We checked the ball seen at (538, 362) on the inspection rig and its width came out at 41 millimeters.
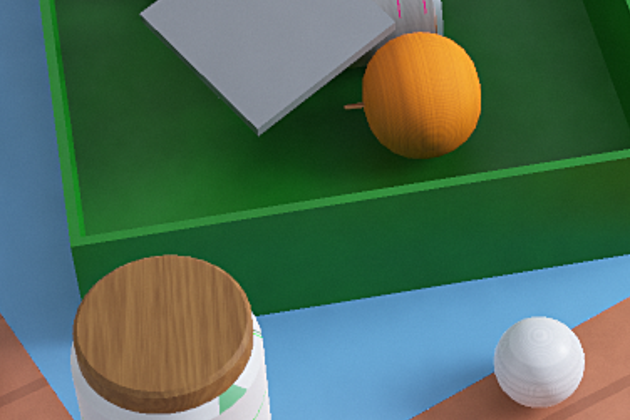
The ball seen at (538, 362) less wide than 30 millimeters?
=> No
